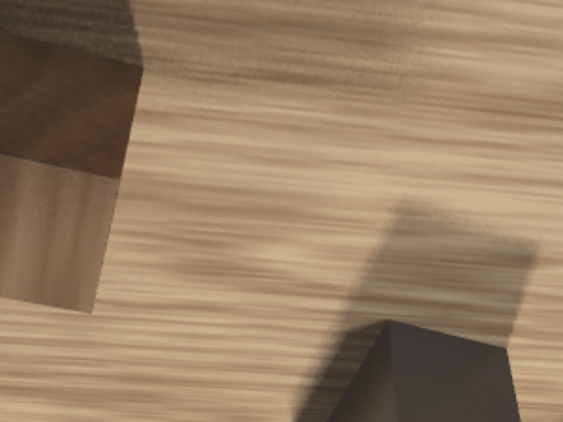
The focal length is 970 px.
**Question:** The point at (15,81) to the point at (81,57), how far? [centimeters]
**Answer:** 1.8 centimetres

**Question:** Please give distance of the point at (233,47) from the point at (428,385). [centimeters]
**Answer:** 10.5 centimetres

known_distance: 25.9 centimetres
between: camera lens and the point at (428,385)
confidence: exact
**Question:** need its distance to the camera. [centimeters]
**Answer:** 25.9 centimetres

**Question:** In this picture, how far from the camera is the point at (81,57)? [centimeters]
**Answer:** 21.8 centimetres

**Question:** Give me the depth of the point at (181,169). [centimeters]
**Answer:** 24 centimetres

